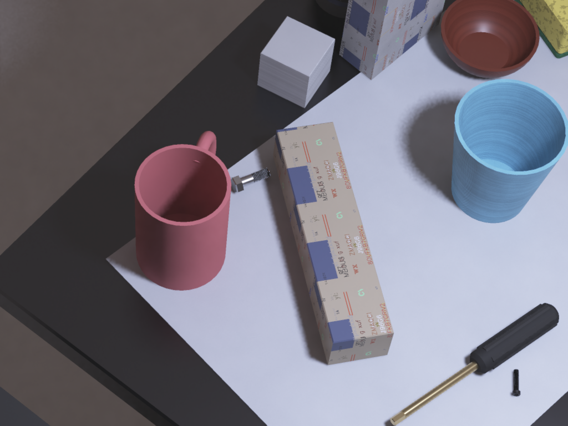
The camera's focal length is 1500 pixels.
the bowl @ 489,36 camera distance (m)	1.286
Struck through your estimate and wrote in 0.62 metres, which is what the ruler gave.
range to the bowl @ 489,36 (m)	0.62
